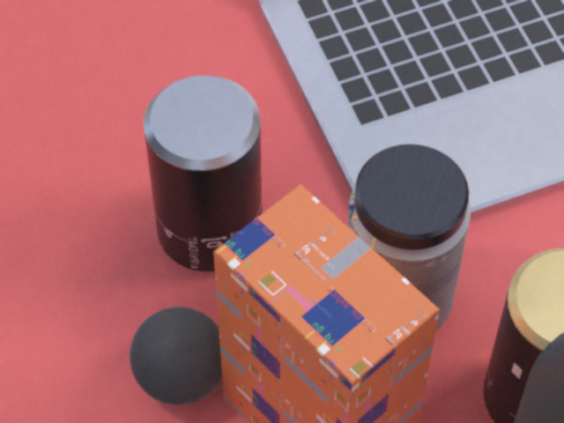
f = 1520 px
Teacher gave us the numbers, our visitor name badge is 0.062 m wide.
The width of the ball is 0.051 m.
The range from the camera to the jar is 0.821 m.
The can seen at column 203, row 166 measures 0.064 m across.
